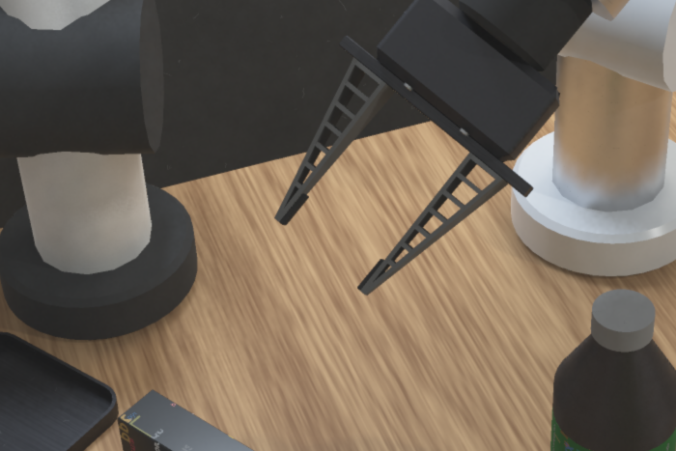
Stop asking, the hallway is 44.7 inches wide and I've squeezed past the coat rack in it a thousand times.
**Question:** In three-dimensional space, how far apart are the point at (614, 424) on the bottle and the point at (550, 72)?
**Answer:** 36.2 inches

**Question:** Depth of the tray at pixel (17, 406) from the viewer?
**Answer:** 40.6 inches

